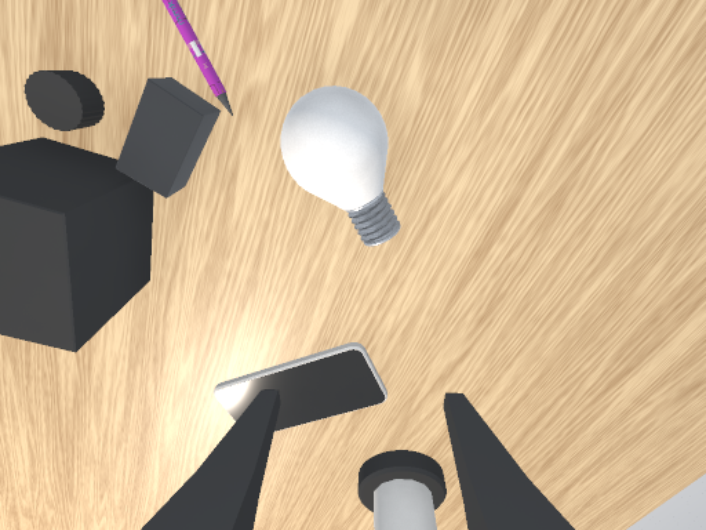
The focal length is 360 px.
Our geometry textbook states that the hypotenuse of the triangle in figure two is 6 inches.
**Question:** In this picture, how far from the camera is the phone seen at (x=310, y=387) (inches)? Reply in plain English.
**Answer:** Looks like 12.4 inches.

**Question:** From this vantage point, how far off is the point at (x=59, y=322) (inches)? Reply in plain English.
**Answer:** About 7.7 inches from the camera.

